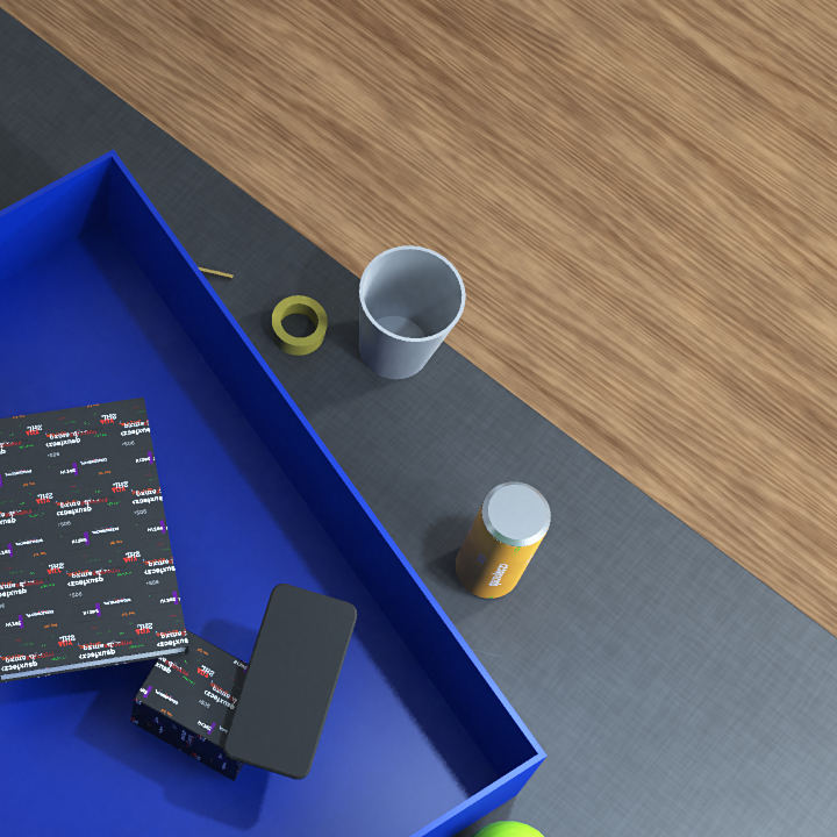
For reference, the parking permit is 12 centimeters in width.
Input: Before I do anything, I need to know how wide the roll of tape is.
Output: I'd put it at 5 centimeters.
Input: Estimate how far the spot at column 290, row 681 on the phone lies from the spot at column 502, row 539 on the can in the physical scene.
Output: roughly 20 centimeters
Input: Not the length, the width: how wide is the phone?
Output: roughly 7 centimeters
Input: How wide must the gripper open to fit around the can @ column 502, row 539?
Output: Roughly 5 centimeters.
